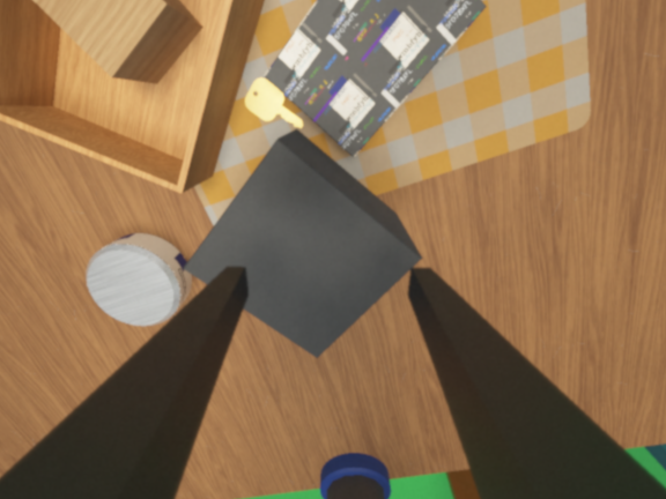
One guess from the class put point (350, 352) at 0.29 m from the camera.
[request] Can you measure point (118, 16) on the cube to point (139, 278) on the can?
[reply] 0.195 m
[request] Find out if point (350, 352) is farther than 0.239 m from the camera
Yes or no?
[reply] Yes
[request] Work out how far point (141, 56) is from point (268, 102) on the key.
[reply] 0.088 m
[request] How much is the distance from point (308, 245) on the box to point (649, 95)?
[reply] 0.286 m
